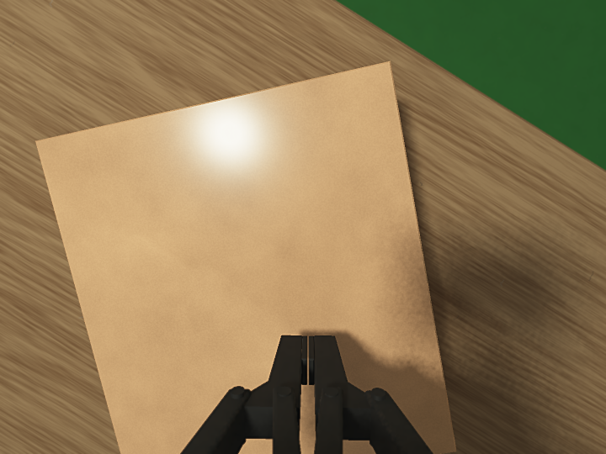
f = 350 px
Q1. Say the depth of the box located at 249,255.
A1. Measured from the camera, the box located at 249,255 is 17.6 centimeters away.

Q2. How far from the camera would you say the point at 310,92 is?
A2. Relative to the camera, the point at 310,92 sits at a depth of 16.6 centimeters.

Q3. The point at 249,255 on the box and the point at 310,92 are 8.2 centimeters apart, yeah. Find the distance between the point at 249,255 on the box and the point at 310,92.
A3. Measured in 3D, the distance from the point at 249,255 on the box to the point at 310,92 is 8.2 centimeters.

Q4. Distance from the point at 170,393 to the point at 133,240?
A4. The 3D distance between the point at 133,240 and the point at 170,393 comes to 8.1 centimeters.

